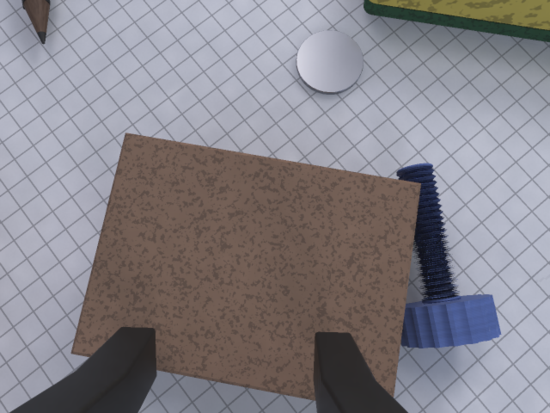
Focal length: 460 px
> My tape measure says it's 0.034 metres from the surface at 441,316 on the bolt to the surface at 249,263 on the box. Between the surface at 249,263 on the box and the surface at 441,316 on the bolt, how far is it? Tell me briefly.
Straight line: 0.034 metres.
